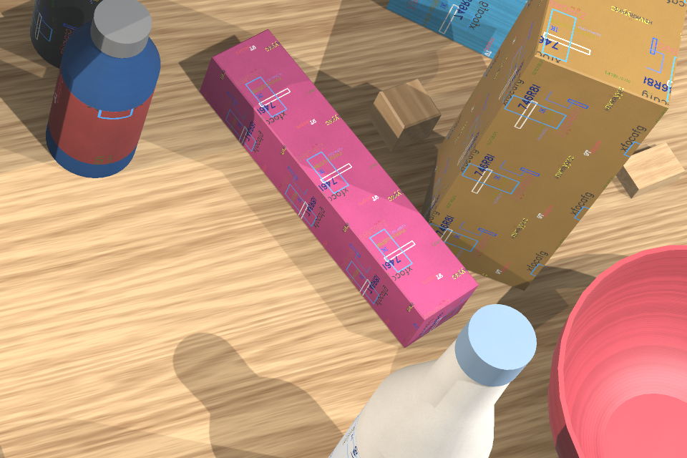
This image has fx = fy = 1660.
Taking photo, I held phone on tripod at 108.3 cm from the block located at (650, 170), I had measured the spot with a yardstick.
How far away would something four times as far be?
433.2 cm
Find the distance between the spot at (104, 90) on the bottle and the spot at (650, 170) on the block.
37.6 cm
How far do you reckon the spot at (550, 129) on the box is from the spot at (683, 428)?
22.8 cm
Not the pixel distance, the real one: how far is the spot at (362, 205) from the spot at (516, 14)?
18.4 cm
